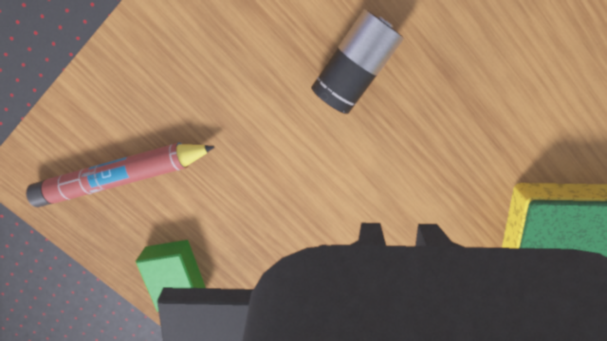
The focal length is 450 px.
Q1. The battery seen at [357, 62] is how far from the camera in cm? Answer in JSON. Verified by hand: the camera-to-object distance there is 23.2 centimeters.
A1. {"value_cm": 23.2}

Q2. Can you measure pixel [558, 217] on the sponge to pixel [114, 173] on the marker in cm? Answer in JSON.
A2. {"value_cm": 26.1}

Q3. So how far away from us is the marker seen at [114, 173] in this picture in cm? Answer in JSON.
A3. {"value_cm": 27.6}

